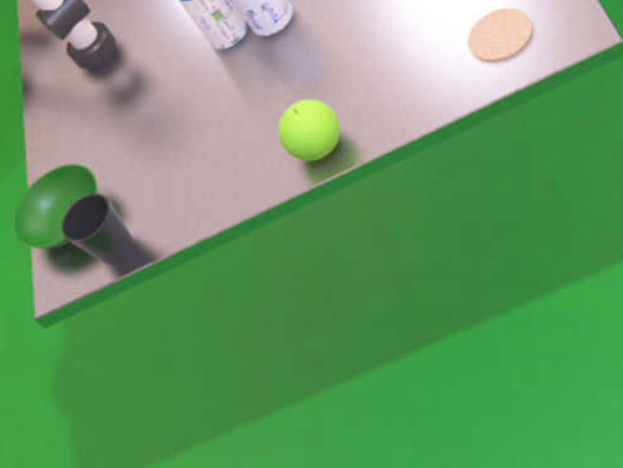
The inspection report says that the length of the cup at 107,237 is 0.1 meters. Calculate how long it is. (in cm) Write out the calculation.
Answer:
Physical size = 10.0 cm (as stated)
So the length is 10.0 cm.
